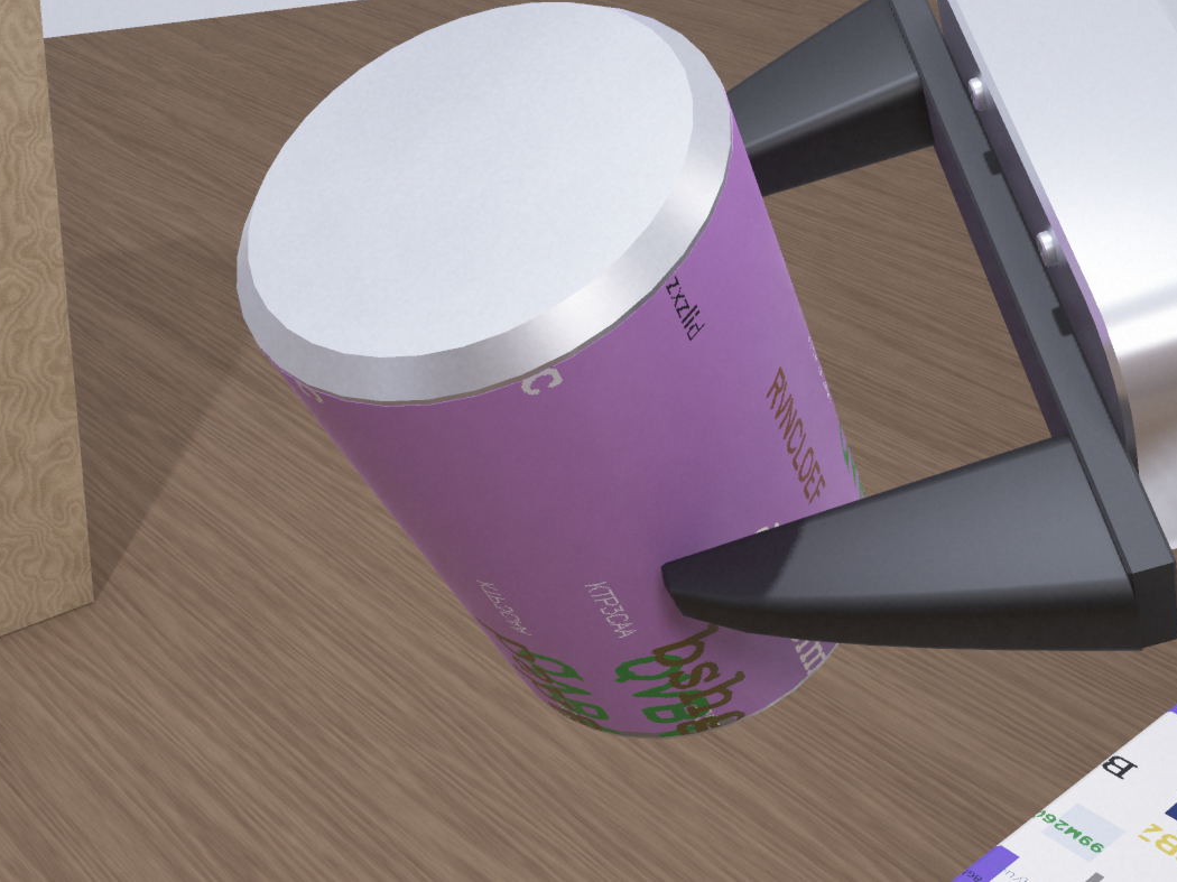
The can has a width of 7 centimetres.
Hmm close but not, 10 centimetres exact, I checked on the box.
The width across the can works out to 10 centimetres.
